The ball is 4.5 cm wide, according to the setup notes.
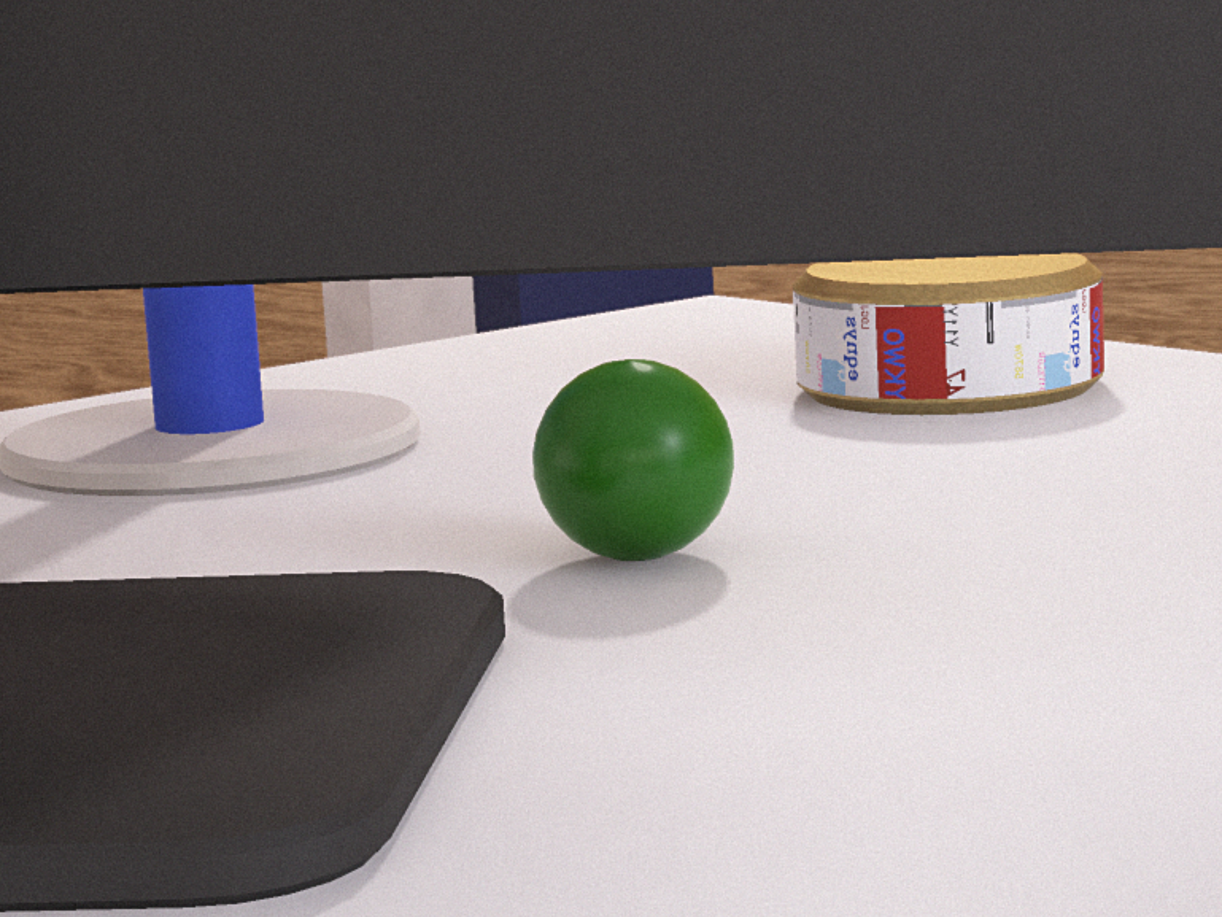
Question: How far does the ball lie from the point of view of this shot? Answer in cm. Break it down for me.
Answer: Physical size ≈ 4.5 cm (your figure)
Opposite edges: (533, 460), (733, 460)
Apparent size = 733 − 533 = 200 px
Focal length ≈ 2920 px
Distance from the camera = focal length × physical size / apparent size = 2920 × 4.5 / 200 = 65.7 cm
